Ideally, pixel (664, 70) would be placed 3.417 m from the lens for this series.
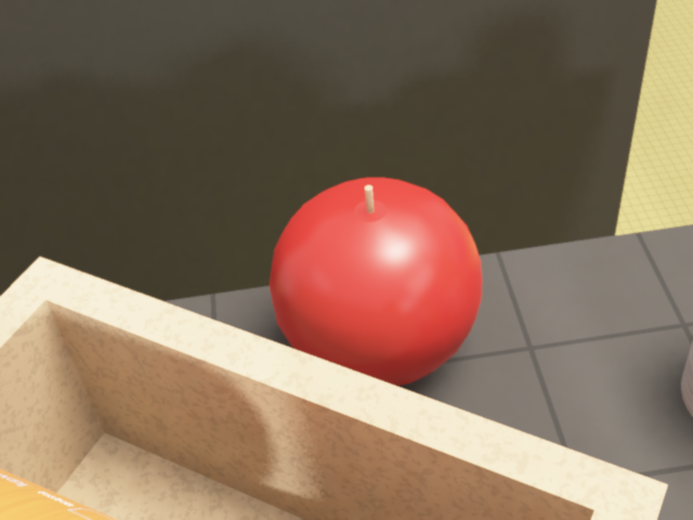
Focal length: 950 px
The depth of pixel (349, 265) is 0.309 m.
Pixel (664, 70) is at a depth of 1.854 m.
